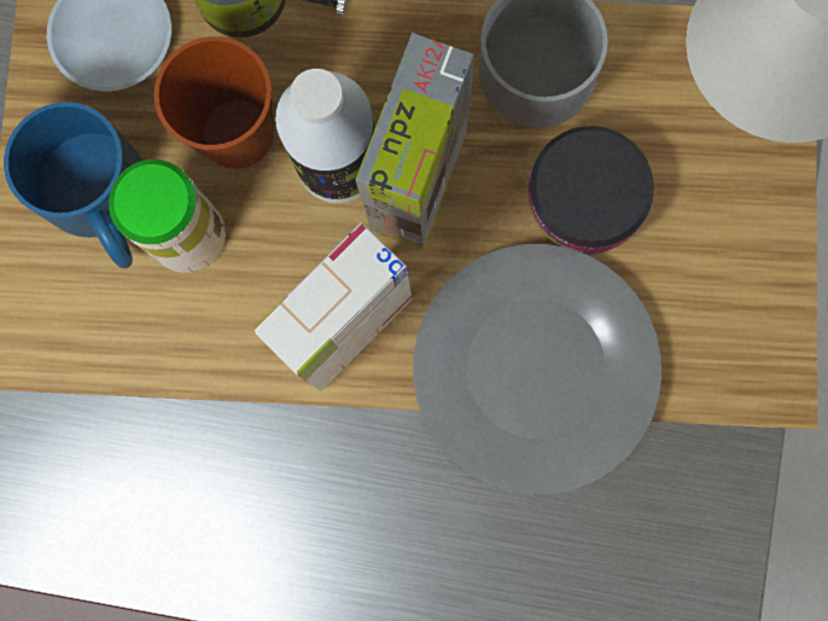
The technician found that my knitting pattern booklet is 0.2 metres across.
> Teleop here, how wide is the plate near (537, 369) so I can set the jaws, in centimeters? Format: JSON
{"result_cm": 16.8}
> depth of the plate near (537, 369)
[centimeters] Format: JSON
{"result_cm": 100.4}
